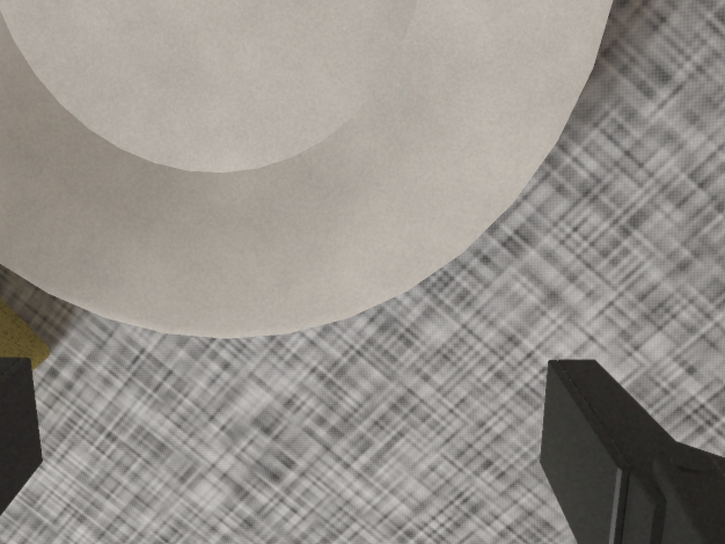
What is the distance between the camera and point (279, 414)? 25.4 centimeters.
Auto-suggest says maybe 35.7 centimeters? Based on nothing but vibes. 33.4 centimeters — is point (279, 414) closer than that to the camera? Yes.
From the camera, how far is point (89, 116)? 22.6 centimeters.
